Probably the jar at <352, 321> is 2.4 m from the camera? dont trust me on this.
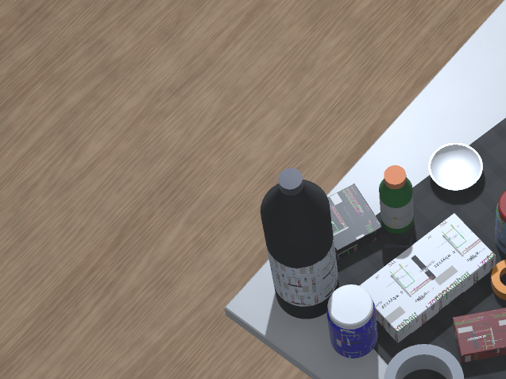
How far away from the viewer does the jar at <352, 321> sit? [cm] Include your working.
Physical span ≈ 6.2 cm
Edge pixels: (328, 323), (375, 319)
Span in the image = sqrt((375 - 328)^2 + (323 - 319)^2) = 47 px
Focal length ≈ 1790 px
Depth = focal length * physical span / span in the image = 1790 * 6.2 / 47 = 236.1 cm
